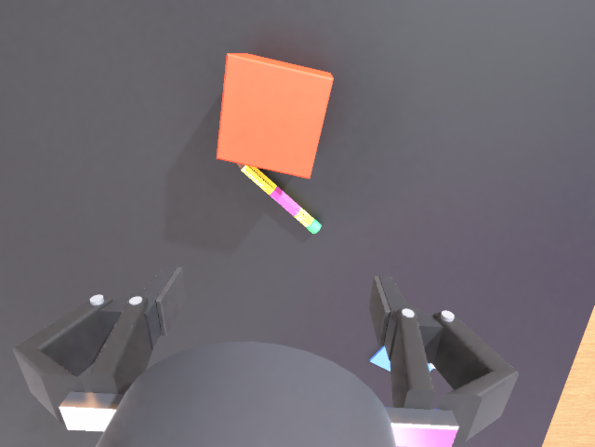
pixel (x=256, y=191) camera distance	26.2 cm
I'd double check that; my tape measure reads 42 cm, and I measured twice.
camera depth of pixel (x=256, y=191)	42 cm
